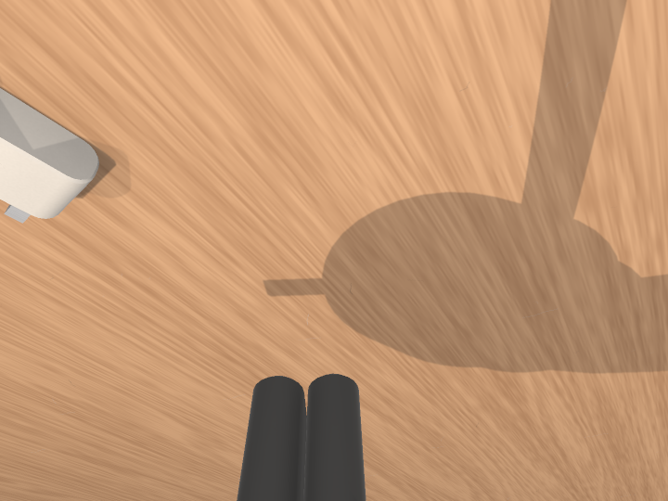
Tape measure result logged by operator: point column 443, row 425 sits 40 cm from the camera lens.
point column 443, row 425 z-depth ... 40 cm
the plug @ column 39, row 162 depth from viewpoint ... 16.9 cm
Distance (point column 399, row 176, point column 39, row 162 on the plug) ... 12.8 cm
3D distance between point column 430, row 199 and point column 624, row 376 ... 22.4 cm
